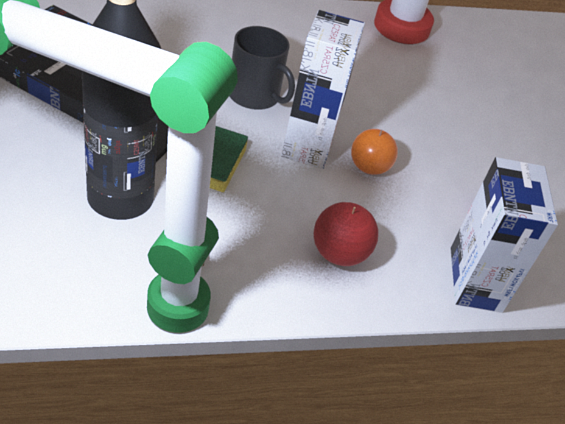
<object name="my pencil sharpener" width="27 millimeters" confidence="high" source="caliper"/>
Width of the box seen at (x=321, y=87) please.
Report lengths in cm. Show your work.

Depth ≈ 102.2 cm
Endpoints: (297, 82), (345, 95)
Size in pixels = √((345 − 297)² + (95 − 82)²) = 50 px
Focal length ≈ 770 px
Physical size = depth × size in pixels / focal length = 102.2 × 50 / 770 = 6.6 cm
